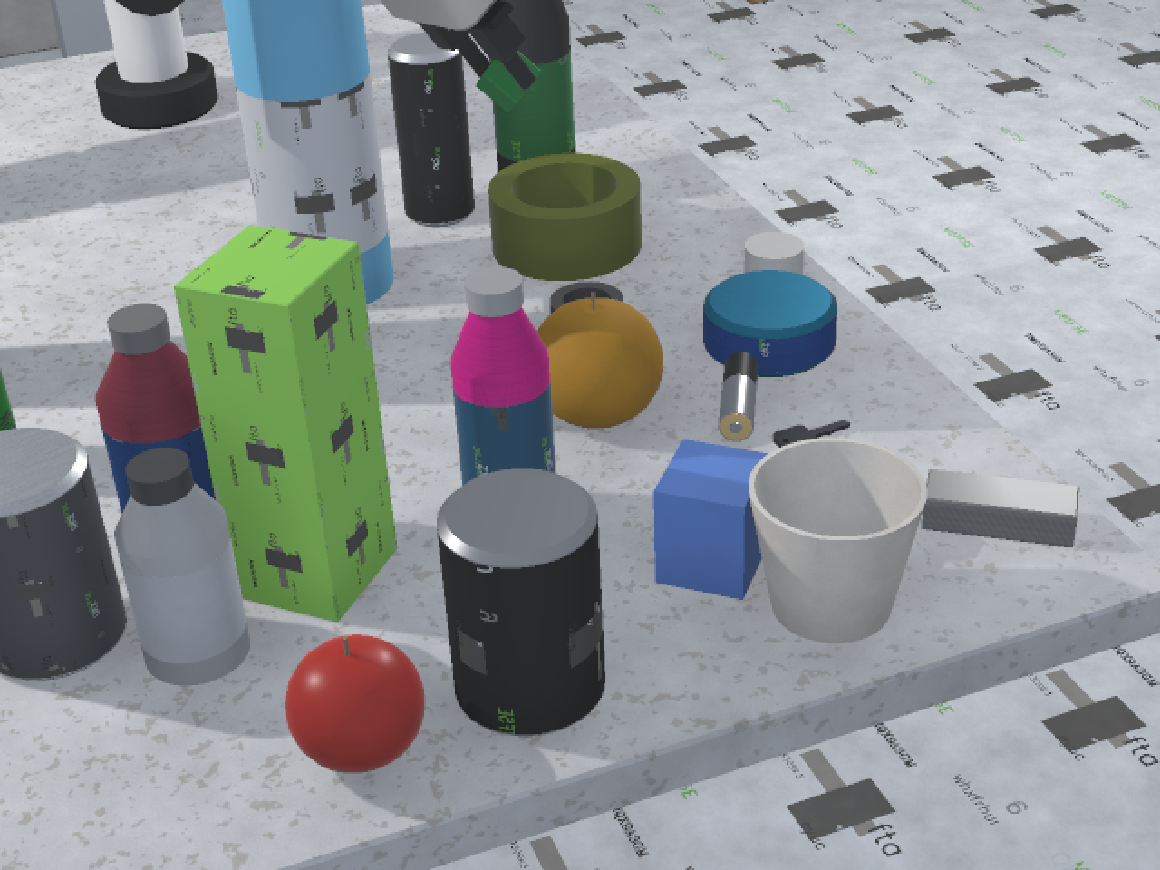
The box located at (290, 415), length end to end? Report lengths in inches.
8 inches.
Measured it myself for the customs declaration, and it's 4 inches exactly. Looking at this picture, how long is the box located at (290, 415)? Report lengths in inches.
4 inches.
